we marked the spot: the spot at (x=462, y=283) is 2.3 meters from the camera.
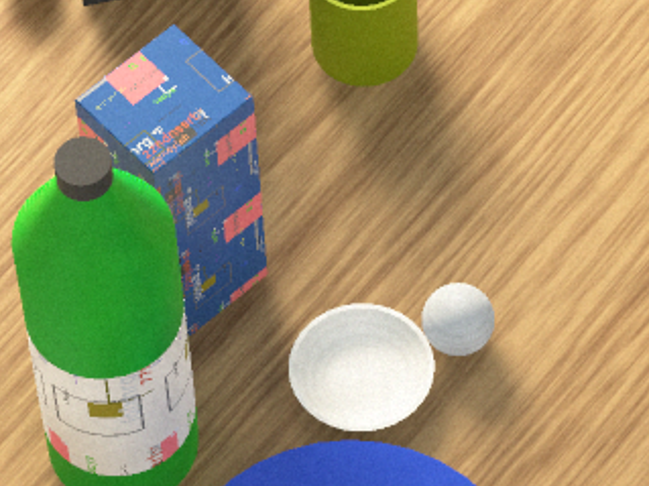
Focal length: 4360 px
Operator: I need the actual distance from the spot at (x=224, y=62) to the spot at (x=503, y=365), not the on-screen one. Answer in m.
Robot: approx. 0.25 meters
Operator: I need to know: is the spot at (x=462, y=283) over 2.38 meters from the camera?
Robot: no
